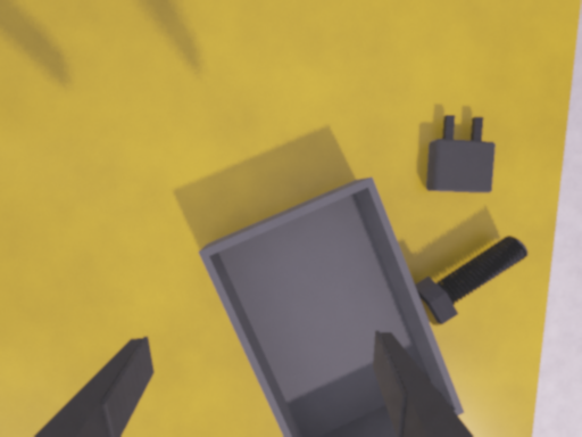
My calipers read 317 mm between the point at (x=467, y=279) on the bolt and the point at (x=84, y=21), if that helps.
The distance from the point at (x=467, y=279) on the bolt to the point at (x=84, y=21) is 317 mm.
